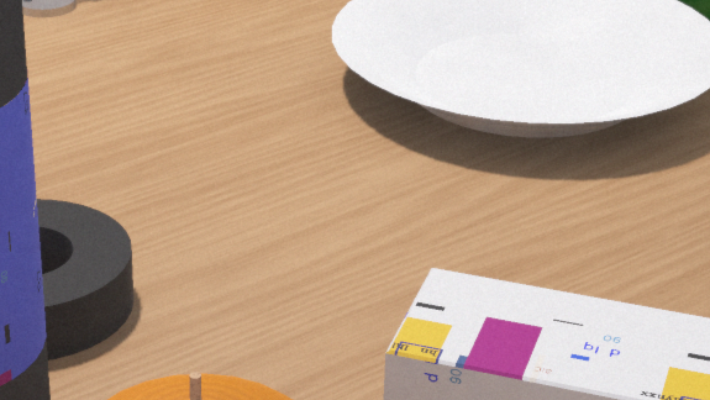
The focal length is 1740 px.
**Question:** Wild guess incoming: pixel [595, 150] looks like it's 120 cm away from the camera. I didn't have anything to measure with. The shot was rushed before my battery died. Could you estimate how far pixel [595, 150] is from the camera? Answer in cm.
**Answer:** 65.1

